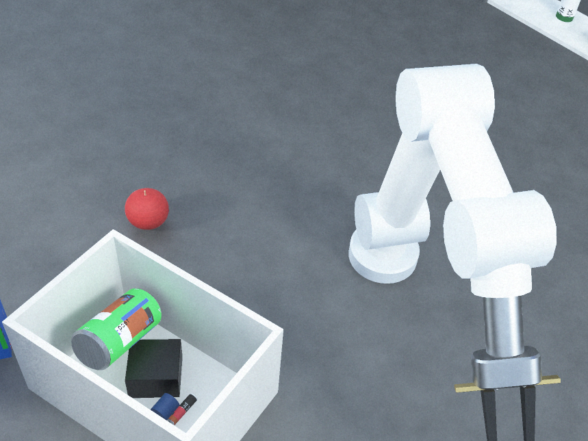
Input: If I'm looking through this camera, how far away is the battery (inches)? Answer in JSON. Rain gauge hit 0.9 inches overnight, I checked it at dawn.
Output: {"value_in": 42.3}
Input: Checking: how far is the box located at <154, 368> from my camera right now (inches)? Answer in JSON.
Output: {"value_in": 42.1}
